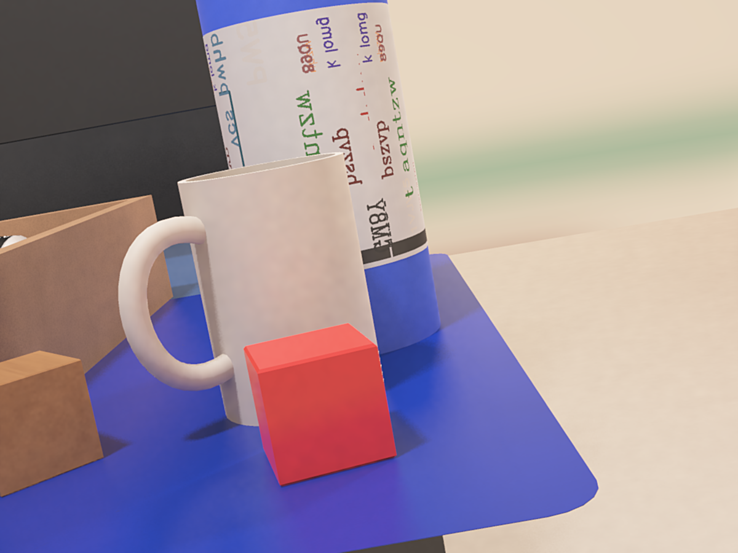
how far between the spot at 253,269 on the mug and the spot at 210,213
Estimated: 26 millimetres.
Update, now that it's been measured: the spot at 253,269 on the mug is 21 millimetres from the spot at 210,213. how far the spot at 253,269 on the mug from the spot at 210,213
21 millimetres, as you mentioned.
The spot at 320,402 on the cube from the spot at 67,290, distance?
200 millimetres
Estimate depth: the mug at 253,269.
The camera is 288 millimetres from the mug at 253,269.
